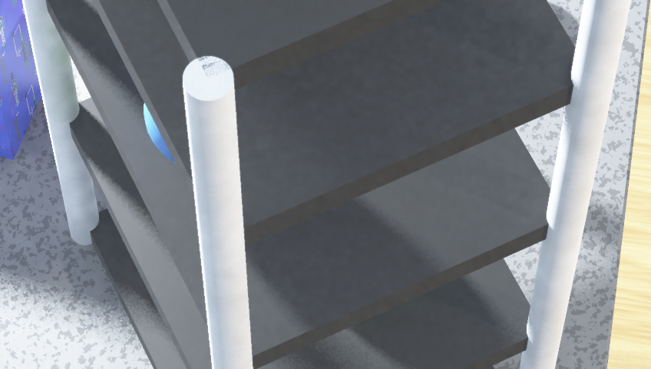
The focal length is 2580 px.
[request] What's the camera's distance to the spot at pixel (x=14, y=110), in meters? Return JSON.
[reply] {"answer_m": 1.61}
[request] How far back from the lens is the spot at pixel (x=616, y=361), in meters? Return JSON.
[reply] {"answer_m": 2.318}
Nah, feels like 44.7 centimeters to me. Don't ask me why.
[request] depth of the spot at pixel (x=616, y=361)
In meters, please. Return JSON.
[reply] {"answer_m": 2.318}
